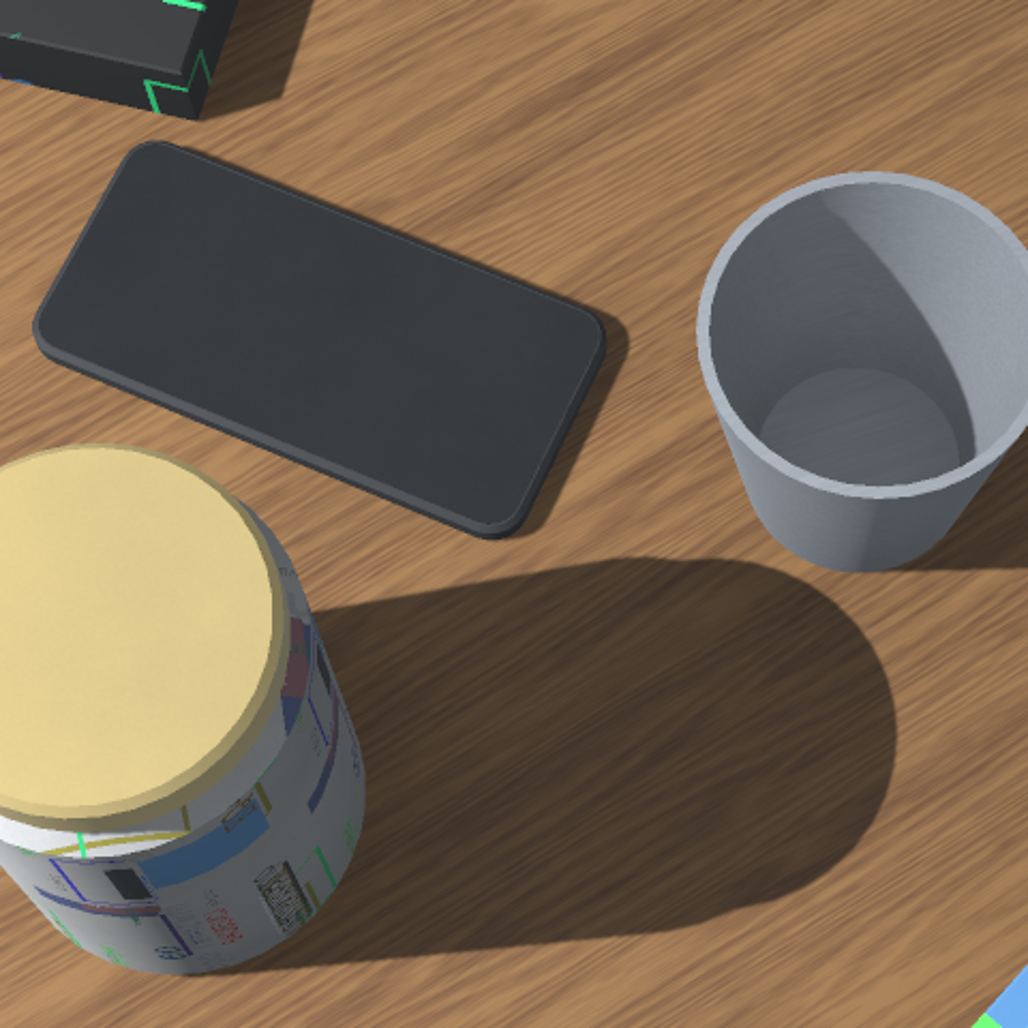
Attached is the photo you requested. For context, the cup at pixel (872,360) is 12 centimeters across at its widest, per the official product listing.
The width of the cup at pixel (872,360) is 12 centimeters.
